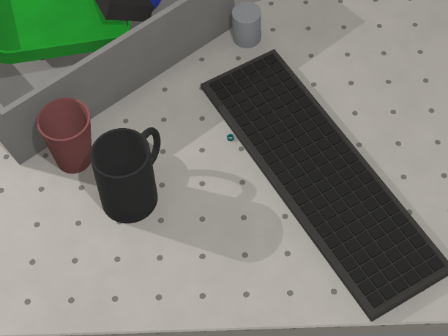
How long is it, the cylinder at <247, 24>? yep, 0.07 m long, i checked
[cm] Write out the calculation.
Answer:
True size = 7.0 cm (your figure)
So the length is 7.0 cm.
